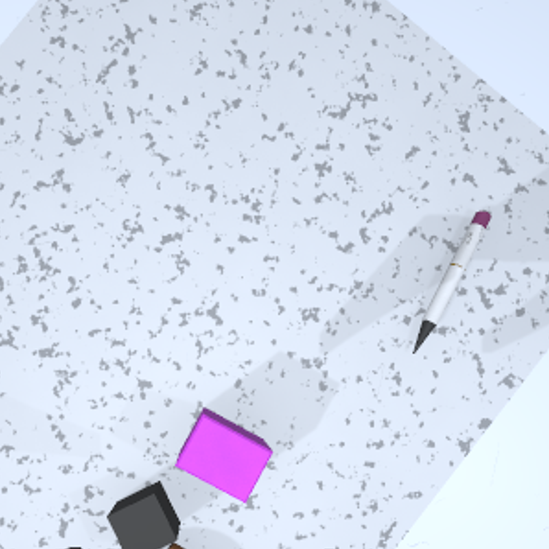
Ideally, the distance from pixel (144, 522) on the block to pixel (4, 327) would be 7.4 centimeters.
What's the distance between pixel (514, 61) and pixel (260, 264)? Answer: roughly 19.7 centimeters
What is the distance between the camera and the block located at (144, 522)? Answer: roughly 20.3 centimeters
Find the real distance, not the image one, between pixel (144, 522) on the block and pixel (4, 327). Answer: roughly 13.7 centimeters
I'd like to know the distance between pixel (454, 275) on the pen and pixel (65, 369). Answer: roughly 23.1 centimeters
